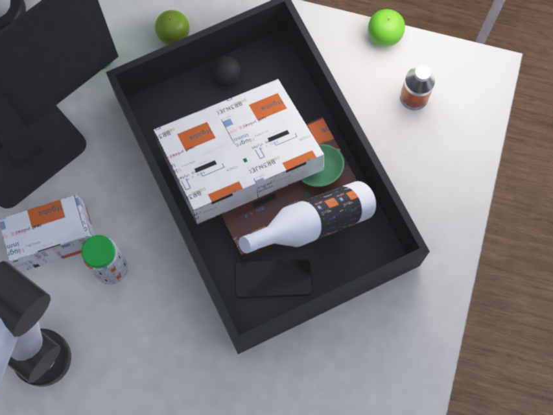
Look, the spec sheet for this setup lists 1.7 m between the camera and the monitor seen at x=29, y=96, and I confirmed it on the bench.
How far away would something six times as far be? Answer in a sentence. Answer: It works out to 10.2 m.
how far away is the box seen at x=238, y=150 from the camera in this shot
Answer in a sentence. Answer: Relative to the camera, the box seen at x=238, y=150 sits at a depth of 1.7 m.
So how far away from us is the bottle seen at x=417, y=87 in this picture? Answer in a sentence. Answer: Seen from the camera, the bottle seen at x=417, y=87 lies at a depth of 1.8 m.
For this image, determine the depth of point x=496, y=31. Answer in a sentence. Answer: In camera coordinates, point x=496, y=31 has a depth of 2.8 m.
